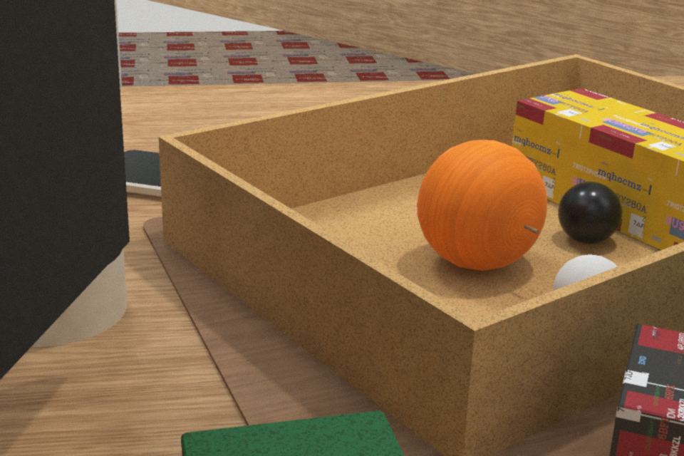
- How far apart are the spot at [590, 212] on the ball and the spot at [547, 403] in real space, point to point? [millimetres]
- about 210 mm
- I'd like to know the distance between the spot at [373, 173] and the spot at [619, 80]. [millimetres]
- about 229 mm
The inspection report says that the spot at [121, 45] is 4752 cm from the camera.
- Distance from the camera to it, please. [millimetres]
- About 4752 mm, going by the photo. Is 4752 cm a typo?
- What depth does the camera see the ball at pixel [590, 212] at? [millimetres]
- about 688 mm
